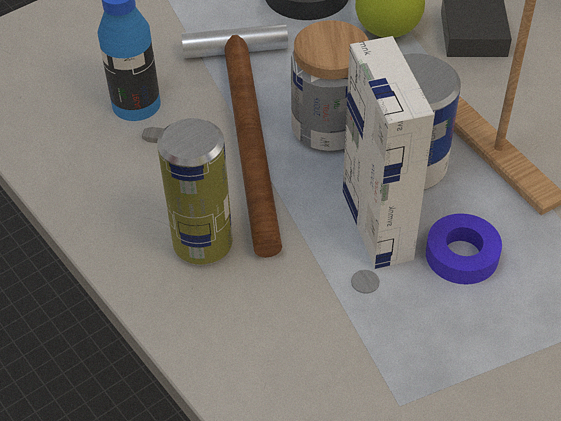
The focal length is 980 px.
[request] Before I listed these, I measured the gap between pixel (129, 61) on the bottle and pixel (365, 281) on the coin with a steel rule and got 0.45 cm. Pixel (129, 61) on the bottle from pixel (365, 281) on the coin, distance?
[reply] I think there's been a mix-up: it looks like 30 cm, not 0.45 cm.
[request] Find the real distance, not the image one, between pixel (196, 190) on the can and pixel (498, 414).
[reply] About 29 cm, straight-line.
